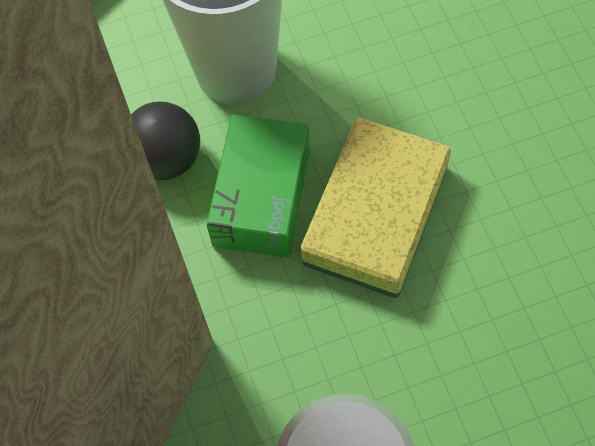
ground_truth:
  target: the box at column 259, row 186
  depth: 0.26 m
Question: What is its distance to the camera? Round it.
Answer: 0.26 m

